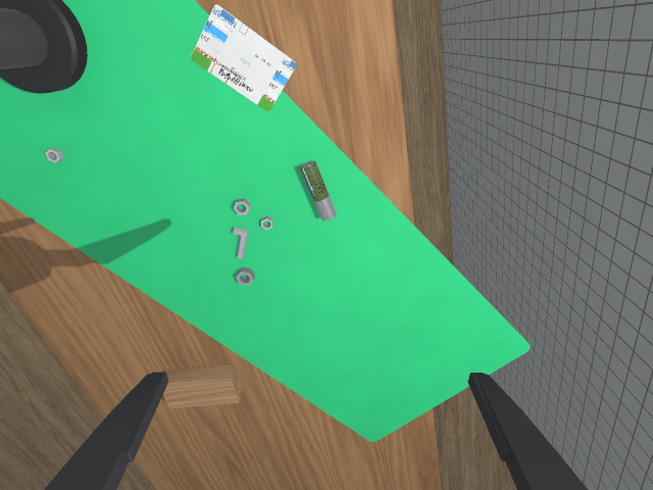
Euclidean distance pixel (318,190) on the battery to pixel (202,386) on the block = 0.332 metres
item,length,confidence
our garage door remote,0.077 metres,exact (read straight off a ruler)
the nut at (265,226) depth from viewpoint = 0.436 metres
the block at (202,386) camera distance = 0.53 metres
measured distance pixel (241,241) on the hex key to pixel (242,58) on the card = 0.193 metres
